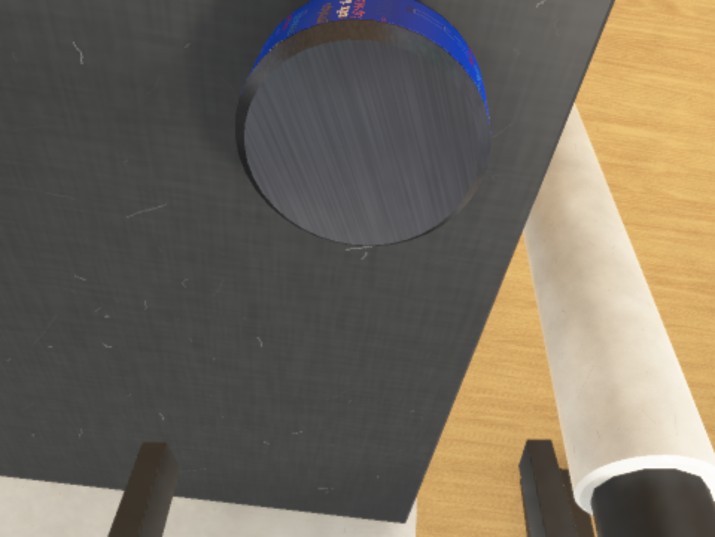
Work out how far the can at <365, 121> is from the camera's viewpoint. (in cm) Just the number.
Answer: 18.1
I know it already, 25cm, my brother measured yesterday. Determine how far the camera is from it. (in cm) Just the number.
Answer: 25
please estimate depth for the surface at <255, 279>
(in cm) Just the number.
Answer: 39.3
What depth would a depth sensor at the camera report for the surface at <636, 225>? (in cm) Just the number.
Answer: 193.8
